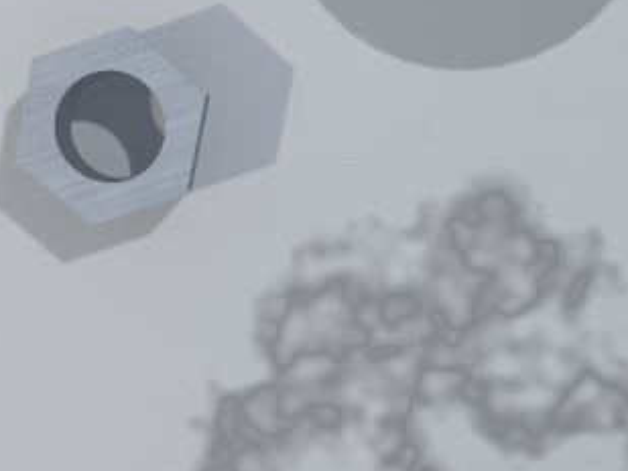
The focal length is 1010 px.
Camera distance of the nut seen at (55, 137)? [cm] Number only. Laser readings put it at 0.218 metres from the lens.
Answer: 21.8
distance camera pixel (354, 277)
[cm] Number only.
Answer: 24.6
